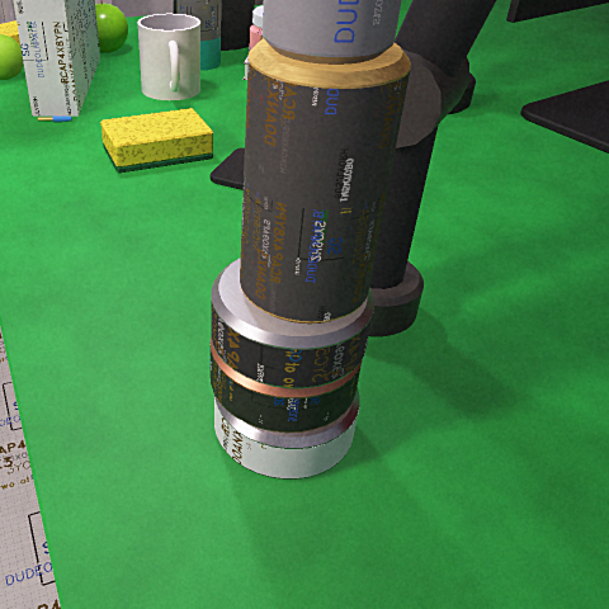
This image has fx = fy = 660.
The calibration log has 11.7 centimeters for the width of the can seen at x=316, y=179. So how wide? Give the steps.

Real span ~ 11.7 cm (given)
Answer: 11.7 cm
